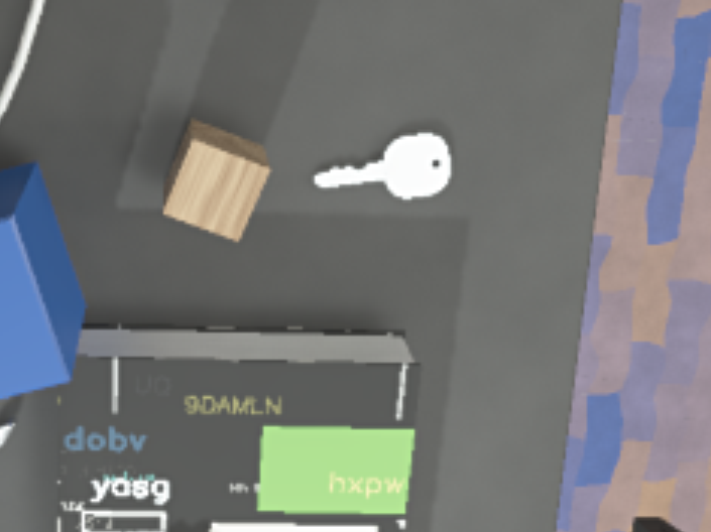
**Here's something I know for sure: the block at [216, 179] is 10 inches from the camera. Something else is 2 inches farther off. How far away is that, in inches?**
12

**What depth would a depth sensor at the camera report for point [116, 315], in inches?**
11.3

